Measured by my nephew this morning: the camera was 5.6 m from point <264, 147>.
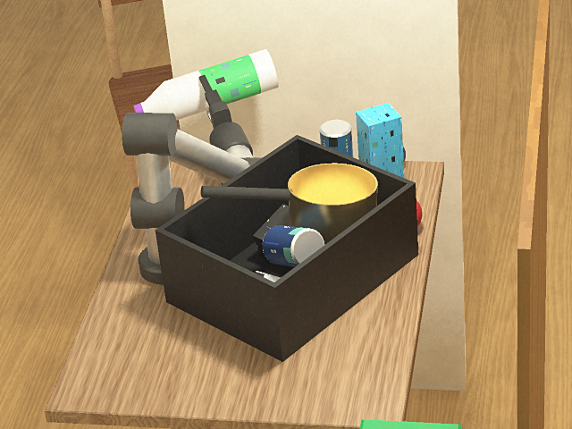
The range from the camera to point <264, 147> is 5.6 m.
